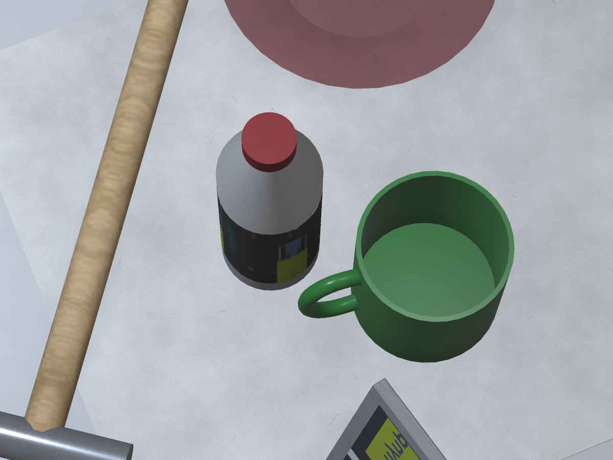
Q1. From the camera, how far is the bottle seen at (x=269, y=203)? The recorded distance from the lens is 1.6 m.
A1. 1.6 m

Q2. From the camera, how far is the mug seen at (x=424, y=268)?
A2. about 1.783 m

